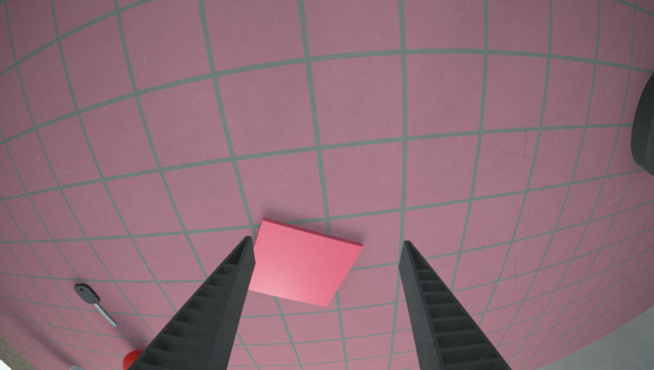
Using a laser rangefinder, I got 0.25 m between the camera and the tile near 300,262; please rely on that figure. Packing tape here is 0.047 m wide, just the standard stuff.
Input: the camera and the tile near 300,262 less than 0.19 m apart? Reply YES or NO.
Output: NO.
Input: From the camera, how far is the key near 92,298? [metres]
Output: 0.275 m.
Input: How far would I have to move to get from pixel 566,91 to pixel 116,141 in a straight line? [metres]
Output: 0.347 m.
